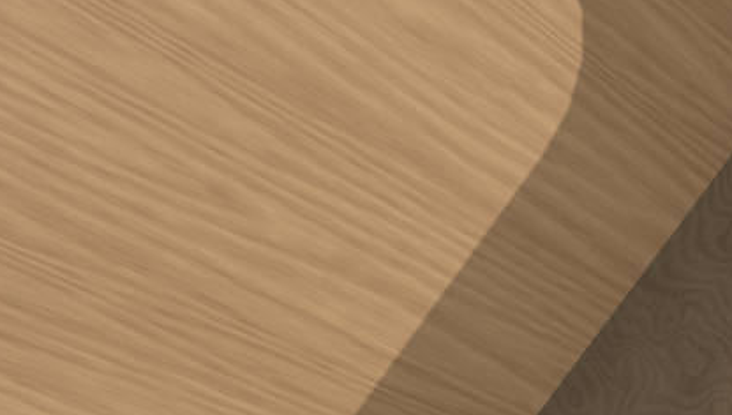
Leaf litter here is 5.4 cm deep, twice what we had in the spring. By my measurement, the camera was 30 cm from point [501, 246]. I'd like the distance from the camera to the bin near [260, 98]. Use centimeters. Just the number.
25
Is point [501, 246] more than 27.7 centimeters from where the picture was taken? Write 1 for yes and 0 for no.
1
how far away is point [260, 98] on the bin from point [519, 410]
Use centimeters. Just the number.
12.4
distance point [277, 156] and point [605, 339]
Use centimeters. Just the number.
11.4
